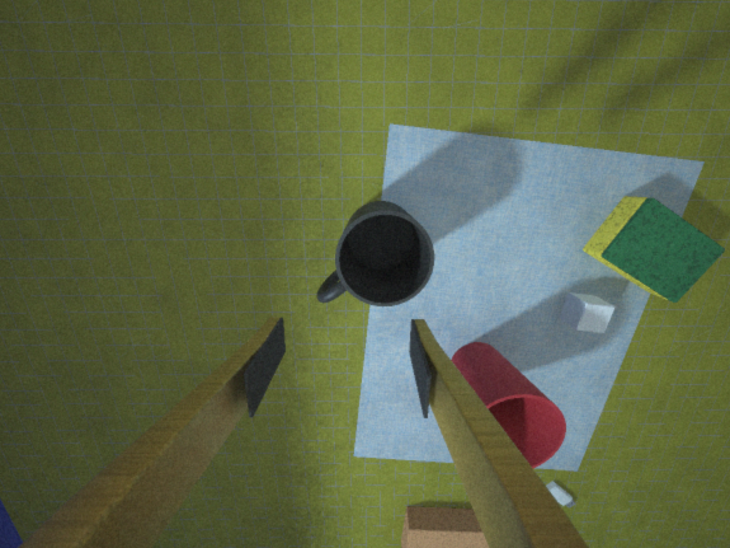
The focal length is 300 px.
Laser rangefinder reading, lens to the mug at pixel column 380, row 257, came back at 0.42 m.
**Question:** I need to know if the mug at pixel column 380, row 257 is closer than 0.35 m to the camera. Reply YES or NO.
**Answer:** NO

